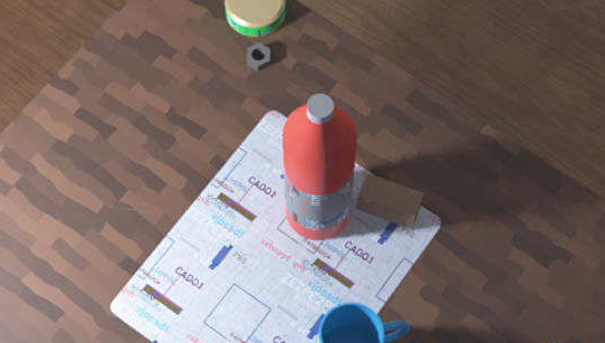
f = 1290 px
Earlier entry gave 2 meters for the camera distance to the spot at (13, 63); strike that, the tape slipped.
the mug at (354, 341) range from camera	1.65 meters.
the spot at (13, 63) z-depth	2.72 meters.
